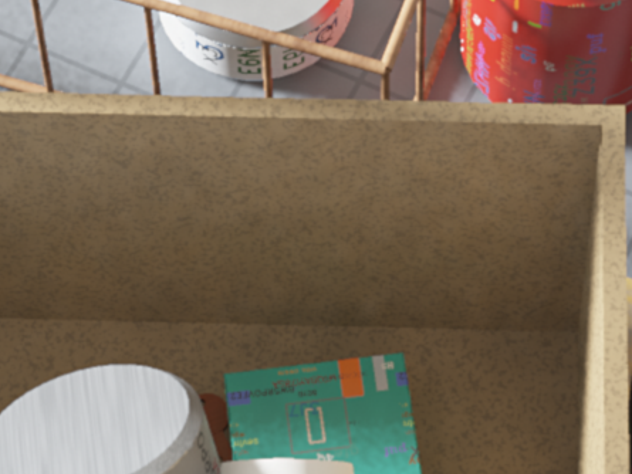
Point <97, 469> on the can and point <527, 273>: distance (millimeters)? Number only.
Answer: 234
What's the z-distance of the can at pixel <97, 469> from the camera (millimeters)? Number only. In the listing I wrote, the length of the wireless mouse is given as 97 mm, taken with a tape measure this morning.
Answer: 1156
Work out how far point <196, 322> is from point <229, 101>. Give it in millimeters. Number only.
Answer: 168
